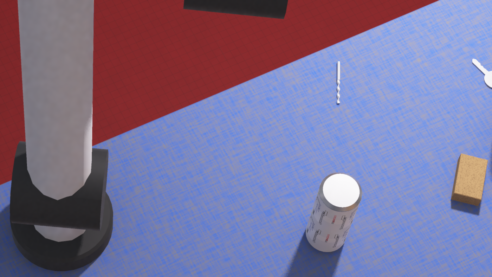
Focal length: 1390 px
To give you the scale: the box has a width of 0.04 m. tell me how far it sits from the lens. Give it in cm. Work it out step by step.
Actual span ≈ 4.0 cm (from the question)
Edges: (455, 177), (484, 182)
Span in pixels = sqrt((484 - 455)^2 + (182 - 177)^2) = 29 px
Distance from the camera = focal length * actual span / span in pixels = 1390 * 4.0 / 29 = 191.7 cm
